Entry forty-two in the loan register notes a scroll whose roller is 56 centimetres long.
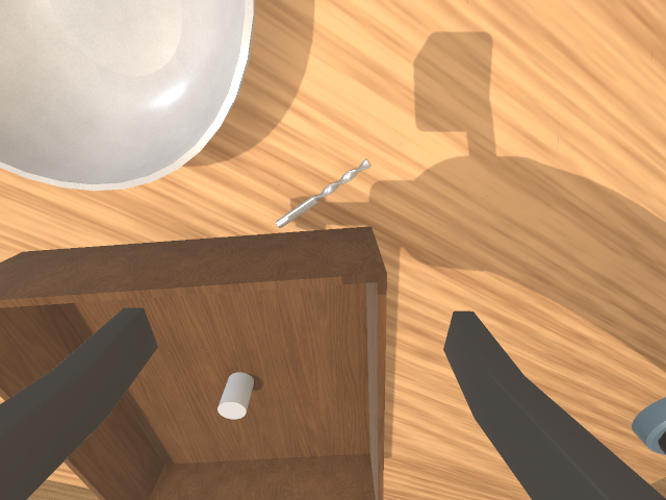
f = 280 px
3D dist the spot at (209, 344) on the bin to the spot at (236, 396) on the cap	5 centimetres
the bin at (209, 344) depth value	26 centimetres
